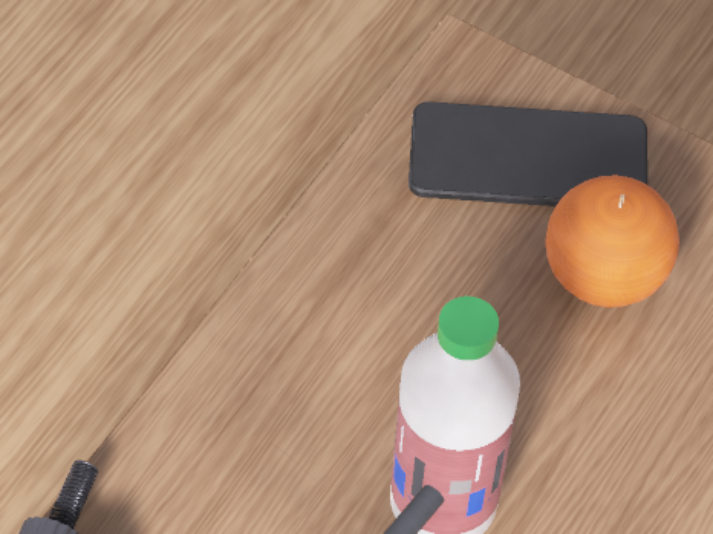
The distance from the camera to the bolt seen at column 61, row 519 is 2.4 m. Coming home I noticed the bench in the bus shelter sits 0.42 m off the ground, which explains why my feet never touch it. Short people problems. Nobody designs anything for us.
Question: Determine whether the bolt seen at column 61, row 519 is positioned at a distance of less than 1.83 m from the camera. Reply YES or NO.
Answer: NO

